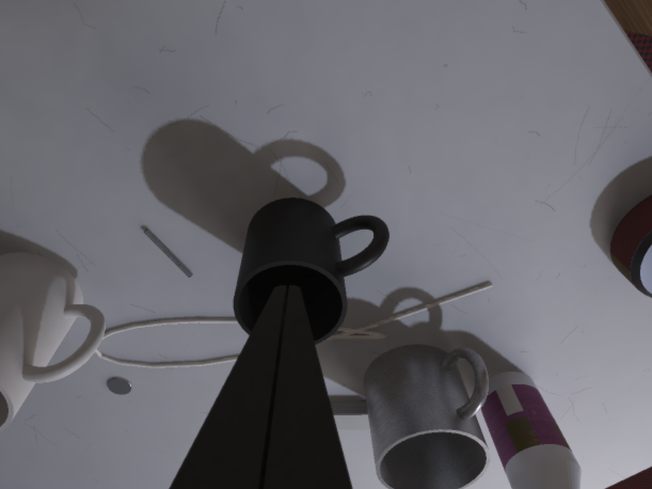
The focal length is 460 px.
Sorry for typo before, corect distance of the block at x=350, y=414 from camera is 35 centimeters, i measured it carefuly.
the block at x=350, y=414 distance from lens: 35 centimeters
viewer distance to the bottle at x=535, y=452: 29.6 centimeters
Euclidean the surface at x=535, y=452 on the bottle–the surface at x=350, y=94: 24.9 centimeters
